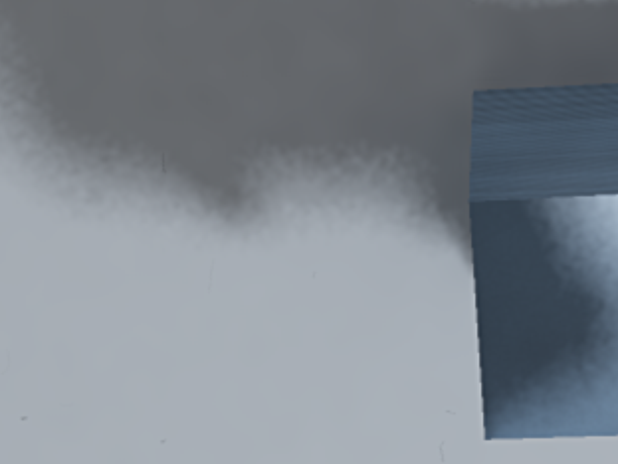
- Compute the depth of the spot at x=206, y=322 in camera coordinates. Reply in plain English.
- I'd estimate 219 millimeters.
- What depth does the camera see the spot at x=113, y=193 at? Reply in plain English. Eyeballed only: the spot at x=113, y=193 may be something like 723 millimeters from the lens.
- I'd say 208 millimeters.
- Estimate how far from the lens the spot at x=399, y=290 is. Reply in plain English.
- 210 millimeters or so.
